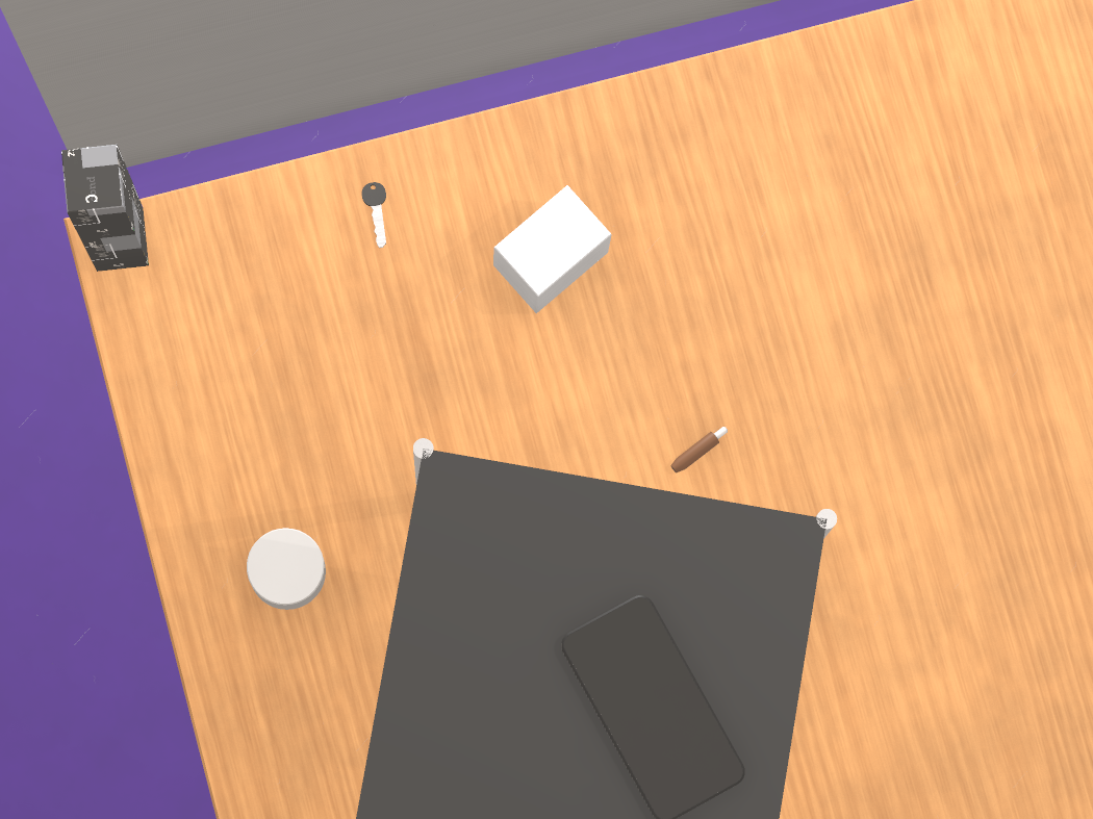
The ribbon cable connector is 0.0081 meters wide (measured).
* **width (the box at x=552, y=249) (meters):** 0.06
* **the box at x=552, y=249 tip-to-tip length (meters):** 0.08
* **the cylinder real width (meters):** 0.06
